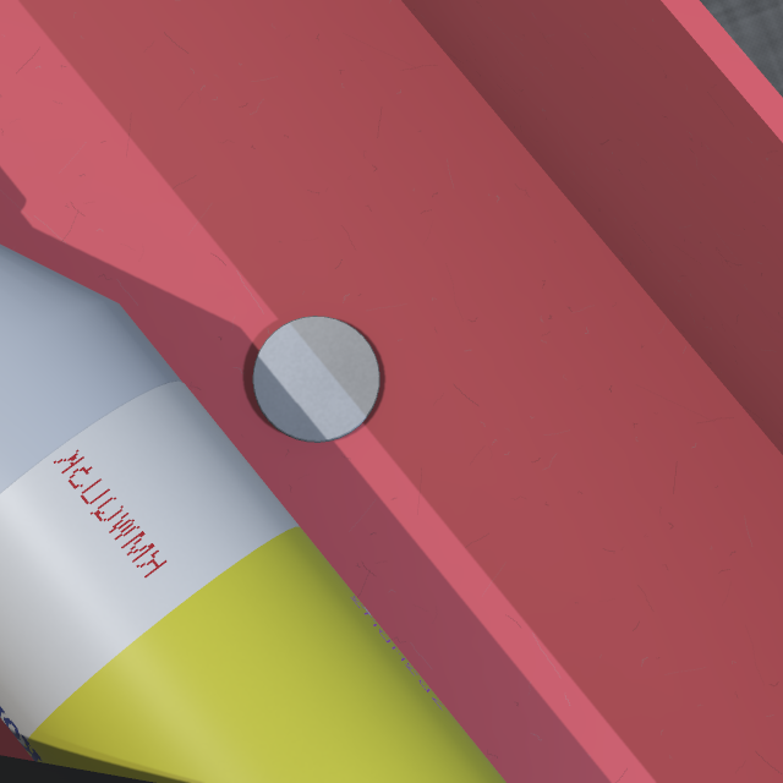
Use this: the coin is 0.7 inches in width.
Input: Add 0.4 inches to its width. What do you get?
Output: 1.1 inches.
